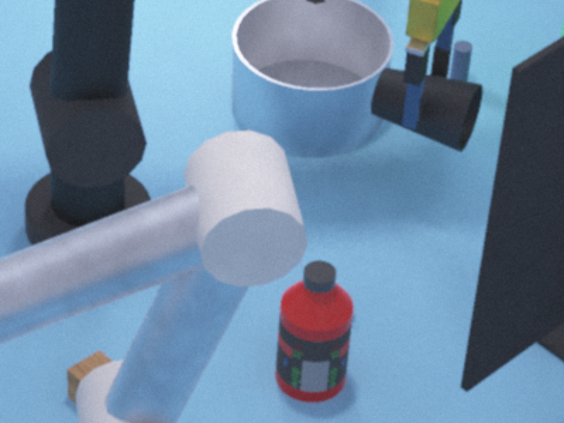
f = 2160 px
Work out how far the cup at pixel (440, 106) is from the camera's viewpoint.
About 2.15 meters.
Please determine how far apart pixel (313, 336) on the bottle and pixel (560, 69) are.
About 0.4 meters.
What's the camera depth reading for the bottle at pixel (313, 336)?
About 1.97 meters.
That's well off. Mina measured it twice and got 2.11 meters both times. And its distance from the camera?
2.11 meters.
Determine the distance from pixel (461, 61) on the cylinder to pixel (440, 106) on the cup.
About 0.24 meters.
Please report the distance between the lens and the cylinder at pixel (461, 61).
About 2.53 meters.
